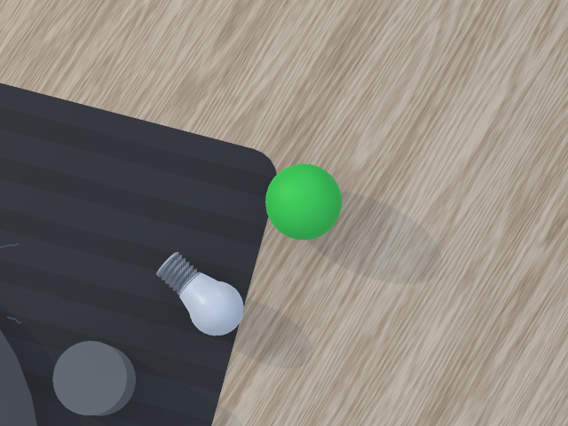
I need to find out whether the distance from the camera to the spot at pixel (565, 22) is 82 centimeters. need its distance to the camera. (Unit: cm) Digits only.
67
